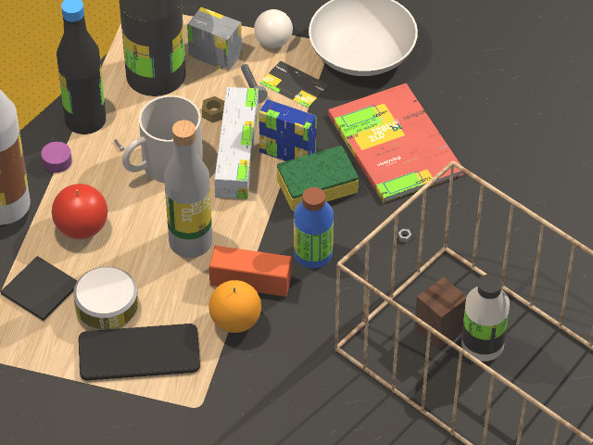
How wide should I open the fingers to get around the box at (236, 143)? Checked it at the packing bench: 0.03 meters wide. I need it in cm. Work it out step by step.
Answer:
Actual span = 3.0 cm (given)
No estimate is needed, so the answer is 3.0 cm.
